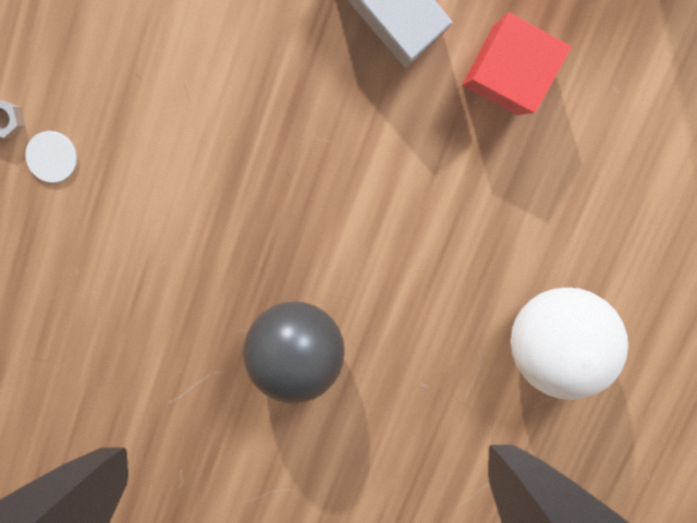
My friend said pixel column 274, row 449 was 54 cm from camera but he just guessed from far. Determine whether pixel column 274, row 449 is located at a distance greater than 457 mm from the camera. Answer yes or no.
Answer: No
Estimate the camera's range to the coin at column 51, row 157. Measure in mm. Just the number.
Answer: 259
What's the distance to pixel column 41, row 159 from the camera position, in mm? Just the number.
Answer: 260
